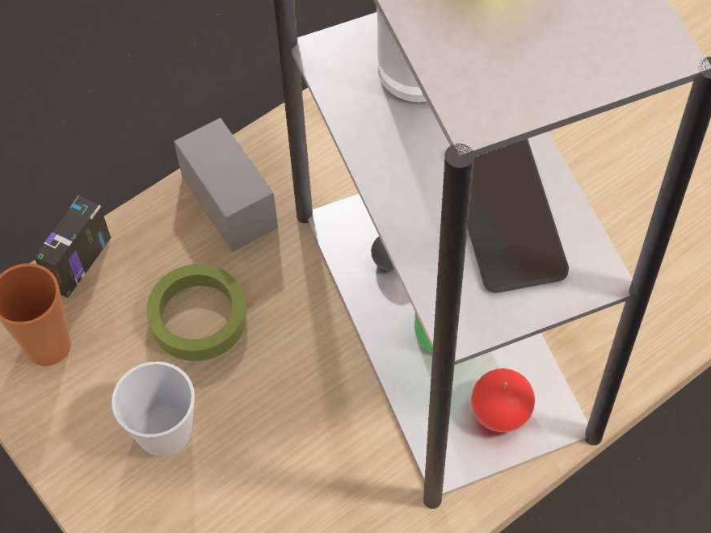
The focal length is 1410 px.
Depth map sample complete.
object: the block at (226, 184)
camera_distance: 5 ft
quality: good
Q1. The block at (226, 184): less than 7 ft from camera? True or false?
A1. True

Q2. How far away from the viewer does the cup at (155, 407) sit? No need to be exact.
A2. 5 ft

